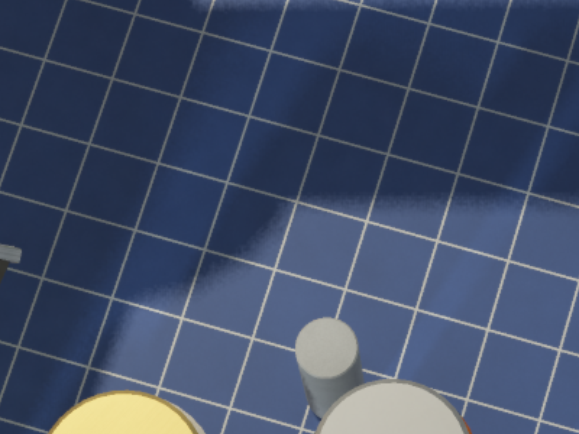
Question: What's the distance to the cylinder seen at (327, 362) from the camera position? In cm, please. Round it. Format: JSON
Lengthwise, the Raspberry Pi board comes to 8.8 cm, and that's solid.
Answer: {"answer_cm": 109}

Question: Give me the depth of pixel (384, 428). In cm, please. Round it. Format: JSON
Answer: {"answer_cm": 101}

